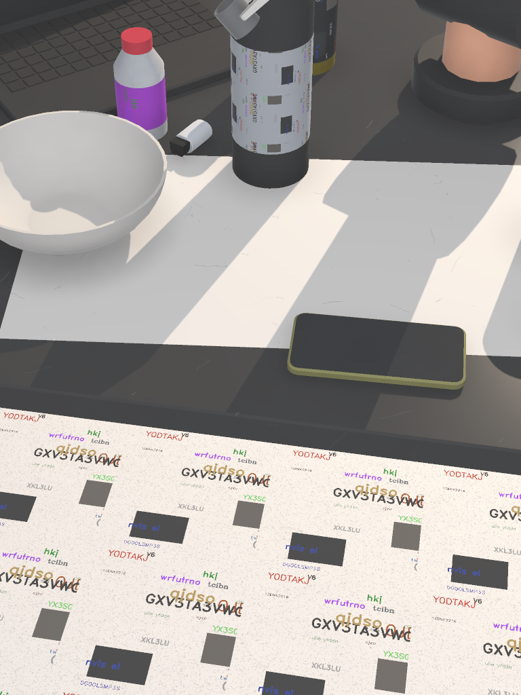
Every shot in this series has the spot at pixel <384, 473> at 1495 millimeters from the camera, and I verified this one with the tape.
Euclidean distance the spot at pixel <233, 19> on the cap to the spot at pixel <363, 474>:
872 millimeters.
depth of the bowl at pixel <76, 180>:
920 millimeters.
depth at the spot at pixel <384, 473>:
1495 millimeters.
